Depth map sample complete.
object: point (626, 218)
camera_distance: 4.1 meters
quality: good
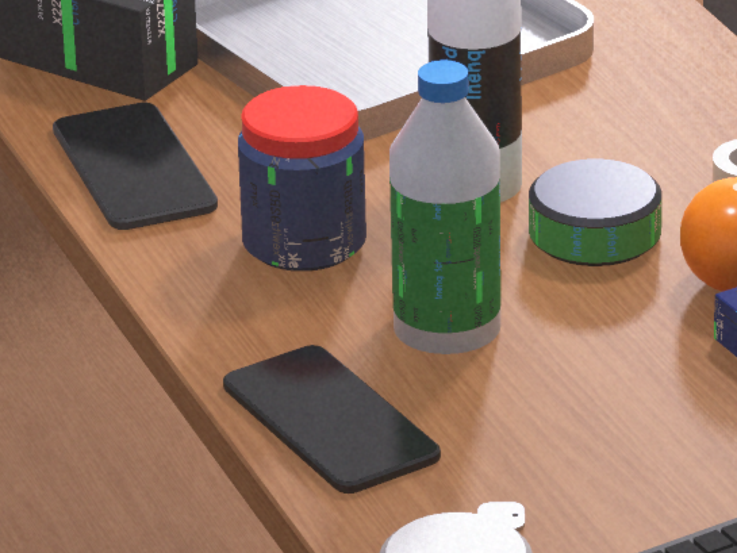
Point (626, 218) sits 4.1 meters from the camera.
